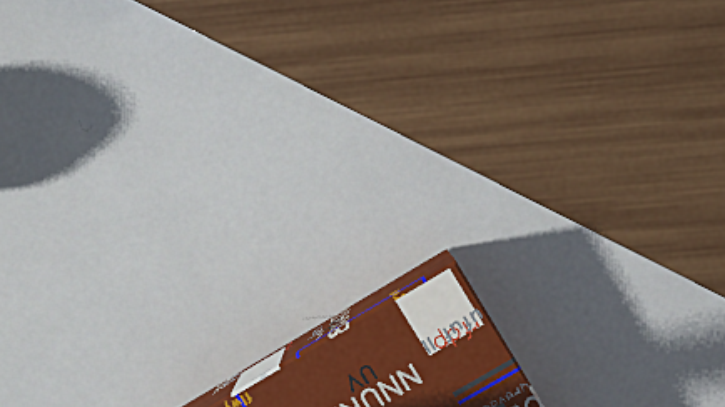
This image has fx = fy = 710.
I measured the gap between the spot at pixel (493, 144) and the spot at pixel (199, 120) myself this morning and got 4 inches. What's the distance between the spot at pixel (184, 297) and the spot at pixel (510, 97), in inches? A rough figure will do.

Straight line: 5 inches.

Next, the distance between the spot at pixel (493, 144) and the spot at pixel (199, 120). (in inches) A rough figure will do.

Straight line: 4 inches.

